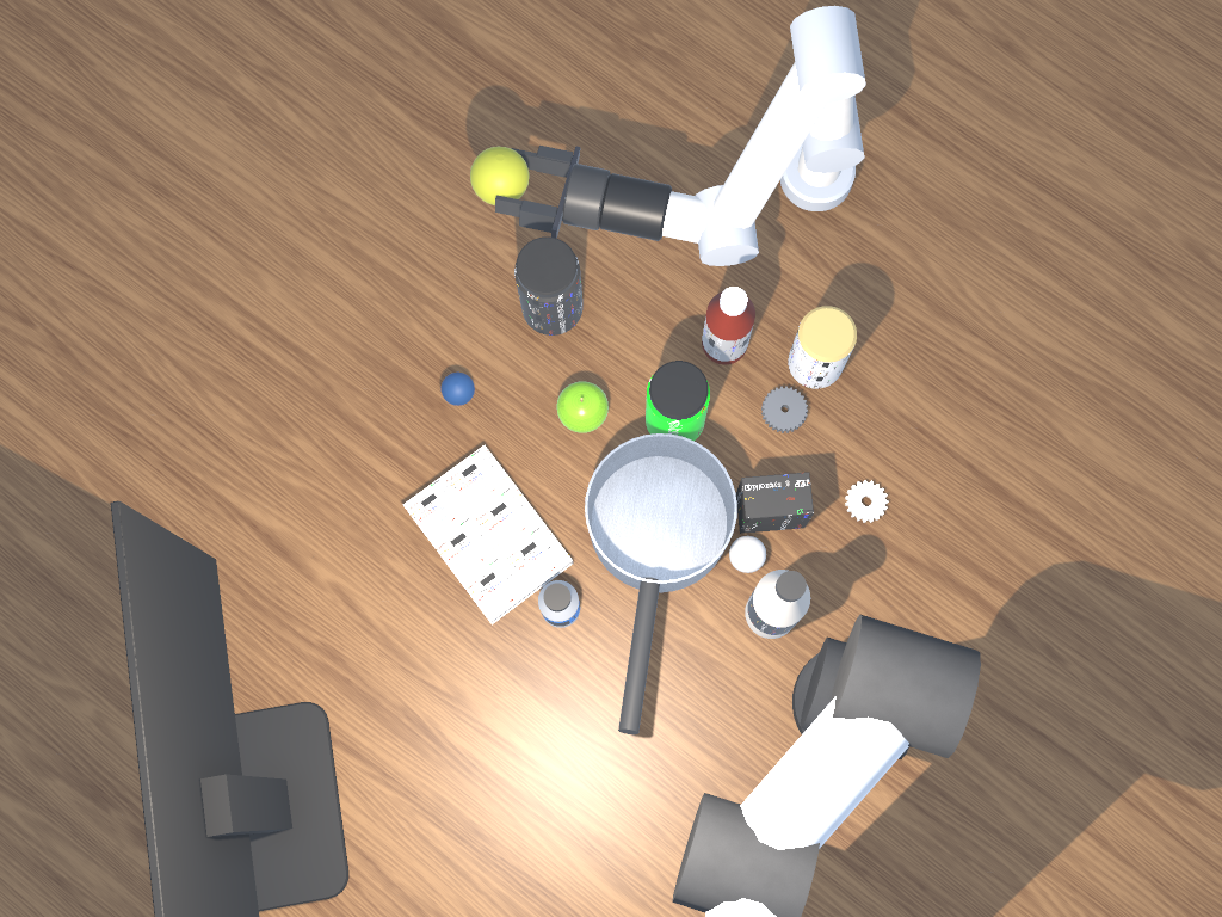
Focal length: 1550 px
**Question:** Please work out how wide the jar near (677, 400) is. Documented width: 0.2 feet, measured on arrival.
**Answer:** 0.2 feet.

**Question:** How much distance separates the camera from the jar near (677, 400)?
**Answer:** 5.1 feet.

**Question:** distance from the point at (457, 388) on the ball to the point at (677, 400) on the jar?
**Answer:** 0.8 feet.

